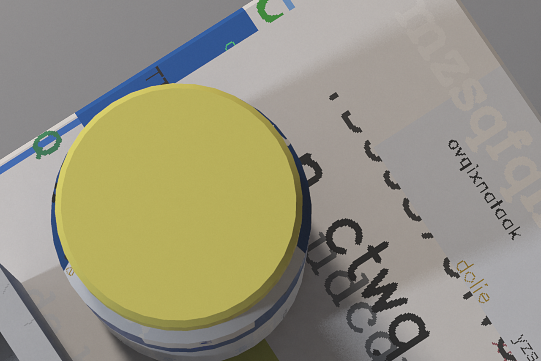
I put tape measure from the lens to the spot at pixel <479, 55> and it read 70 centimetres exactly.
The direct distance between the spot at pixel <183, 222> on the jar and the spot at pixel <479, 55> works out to 17.2 centimetres.
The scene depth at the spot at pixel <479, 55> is 70 centimetres.
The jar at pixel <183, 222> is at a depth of 57.5 centimetres.
